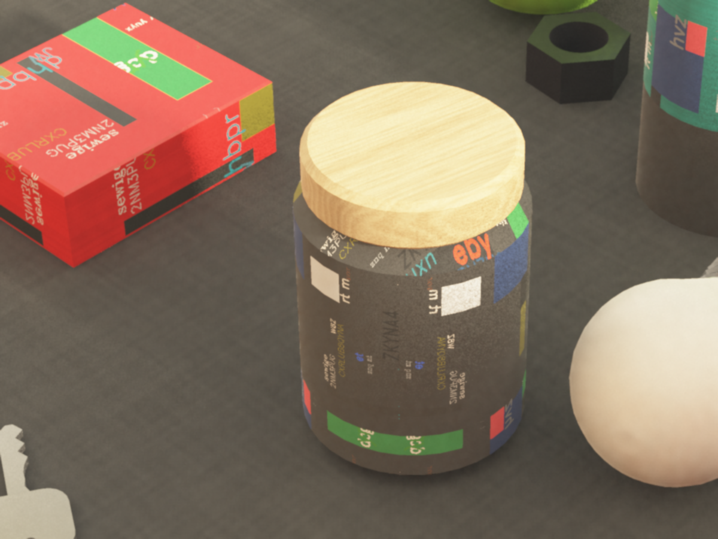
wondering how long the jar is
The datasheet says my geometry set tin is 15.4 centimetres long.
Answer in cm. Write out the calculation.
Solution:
Depth ≈ 54.9 cm
Edges: (412, 82), (412, 475)
Span in pixels = 475 - 82 = 393 px
Focal length ≈ 2030 px
True span = depth · span in pixels / focal length = 54.9 · 393 / 2030 = 10.6 cm
